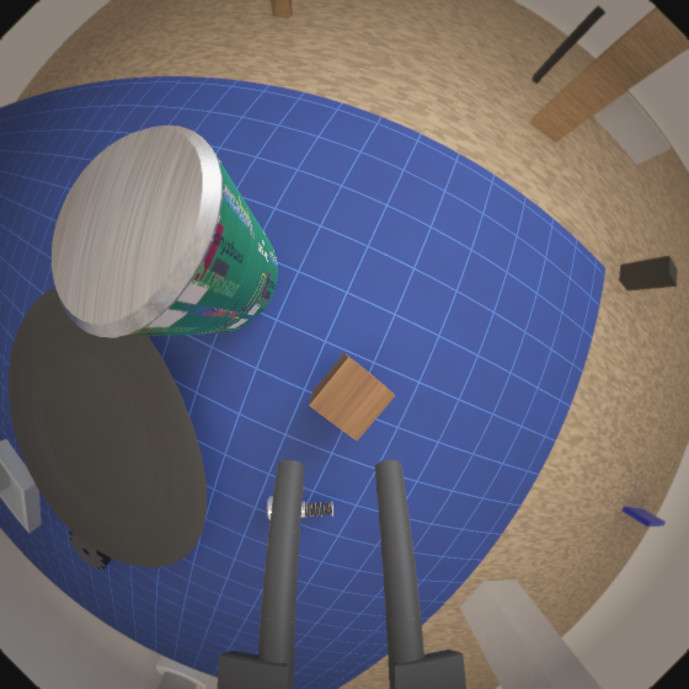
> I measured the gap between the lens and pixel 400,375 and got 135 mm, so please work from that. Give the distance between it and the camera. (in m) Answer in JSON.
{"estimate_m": 0.135}
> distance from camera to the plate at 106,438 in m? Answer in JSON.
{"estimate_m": 0.123}
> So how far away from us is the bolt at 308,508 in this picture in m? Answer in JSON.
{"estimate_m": 0.126}
